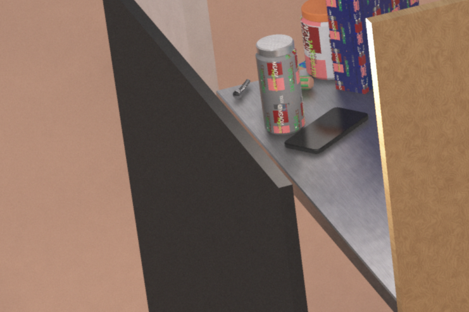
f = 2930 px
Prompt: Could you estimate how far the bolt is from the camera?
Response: Approximately 4.86 meters

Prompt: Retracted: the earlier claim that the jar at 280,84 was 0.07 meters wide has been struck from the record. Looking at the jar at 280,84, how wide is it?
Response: Approximately 0.06 meters

